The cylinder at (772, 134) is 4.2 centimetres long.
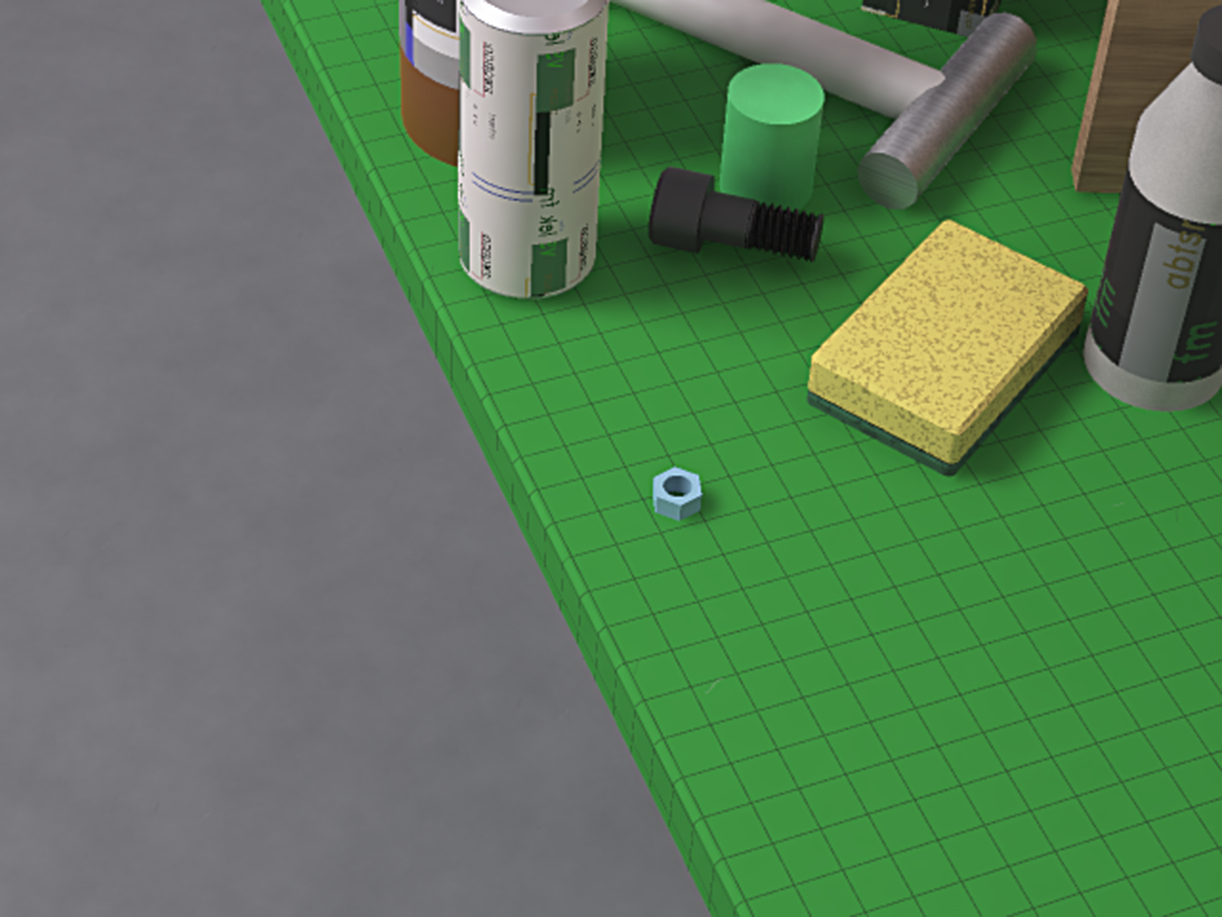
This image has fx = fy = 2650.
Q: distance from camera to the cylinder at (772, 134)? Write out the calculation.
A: Actual span = 4.2 cm (as stated)
Edges: (762, 200), (779, 66)
Span in the image = √((779 - 762)² + (200 - 66)²) = 135 px
Depth = focal length · actual span / span in the image = 2650 · 4.2 / 135 = 82.4 cm
